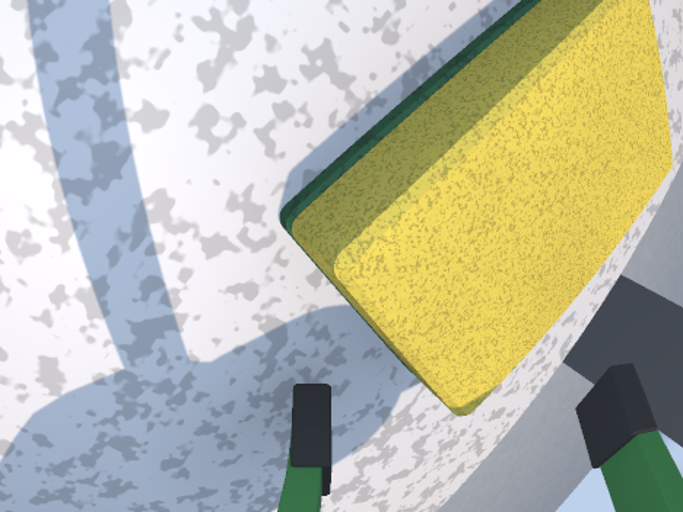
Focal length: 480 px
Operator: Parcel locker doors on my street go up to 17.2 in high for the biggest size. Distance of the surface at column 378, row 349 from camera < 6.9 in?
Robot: yes
